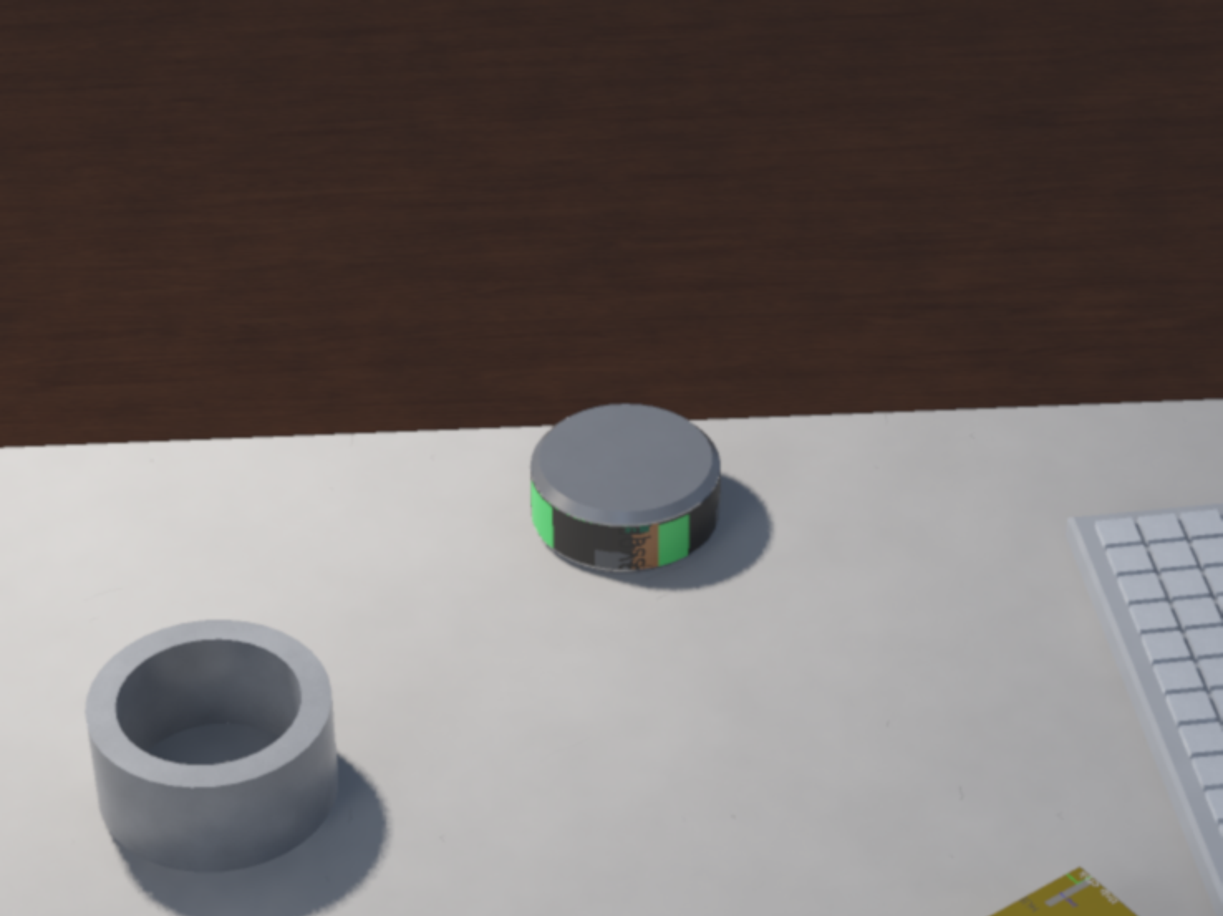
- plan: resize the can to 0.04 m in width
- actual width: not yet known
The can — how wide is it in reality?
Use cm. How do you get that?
Distance from the camera ≈ 141.4 cm
Opposite edges: (531, 488), (720, 488)
Span in the image = 720 - 531 = 189 px
Focal length ≈ 3200 px
Actual span = distance from the camera × span in the image / focal length = 141.4 × 189 / 3200 = 8.4 cm
